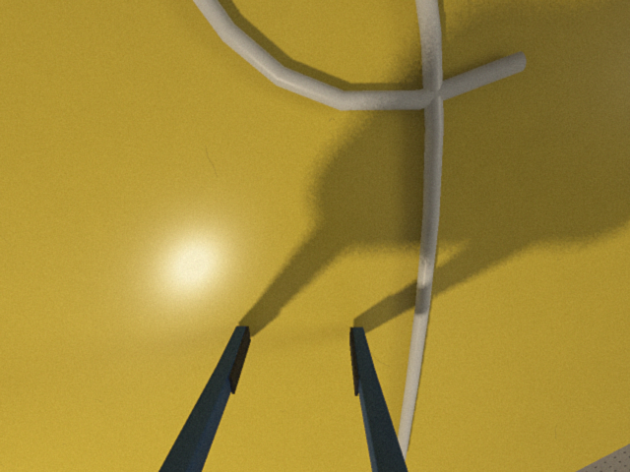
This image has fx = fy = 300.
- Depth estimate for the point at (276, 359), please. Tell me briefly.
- Somewhere near 0.158 meters.
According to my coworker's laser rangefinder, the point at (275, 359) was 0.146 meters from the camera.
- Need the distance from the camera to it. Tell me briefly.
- Based on your figure, 0.146 meters.
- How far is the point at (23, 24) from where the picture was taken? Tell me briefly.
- Depth: 0.093 meters.
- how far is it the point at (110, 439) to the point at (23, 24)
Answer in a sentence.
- I get 0.196 meters.
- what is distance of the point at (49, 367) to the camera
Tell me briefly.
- 0.148 meters.
